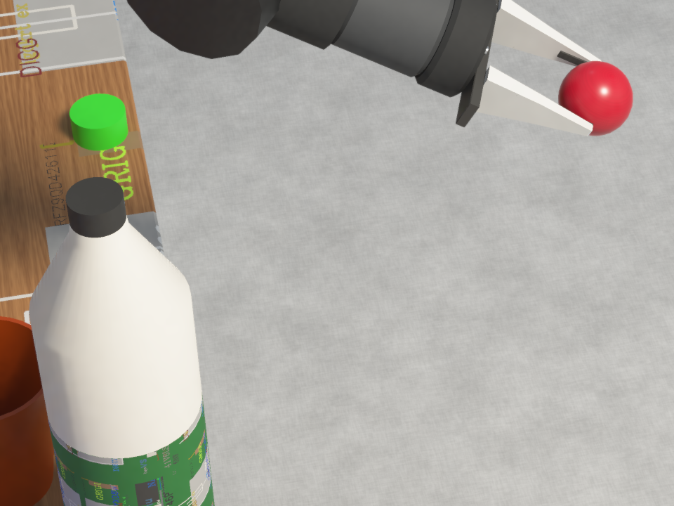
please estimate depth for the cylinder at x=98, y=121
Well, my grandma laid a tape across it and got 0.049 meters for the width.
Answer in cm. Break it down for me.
True size = 4.9 cm (given)
Edge pixels: (72, 126), (126, 118)
Apparent size = √((126 − 72)² + (126 − 118)²) = 55 px
Focal length ≈ 2210 px
Distance = focal length × true size ÷ apparent size = 2210 × 4.9 ÷ 55 = 196.9 cm
